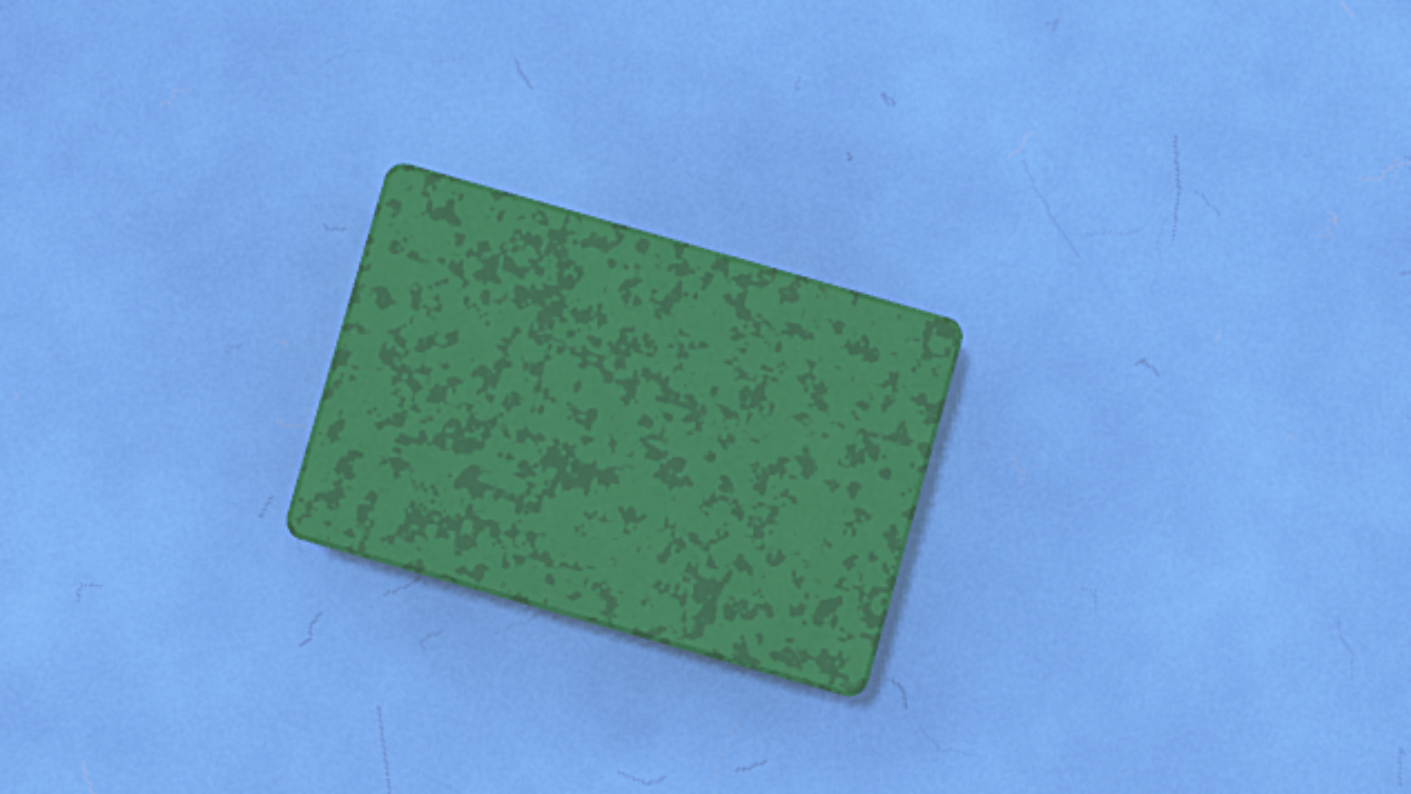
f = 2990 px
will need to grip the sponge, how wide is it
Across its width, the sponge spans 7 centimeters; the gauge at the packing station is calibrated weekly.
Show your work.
True span: about 7.0 cm, as given
Answer: 7.0 cm
